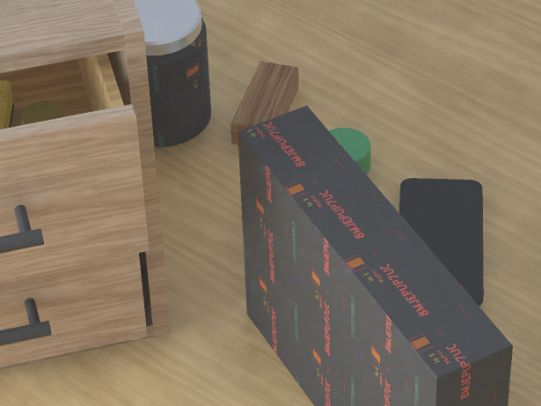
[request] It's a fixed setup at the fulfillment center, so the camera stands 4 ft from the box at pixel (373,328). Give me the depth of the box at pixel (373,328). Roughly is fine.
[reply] 4 ft
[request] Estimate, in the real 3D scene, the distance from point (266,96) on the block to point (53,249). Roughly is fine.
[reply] 1 ft
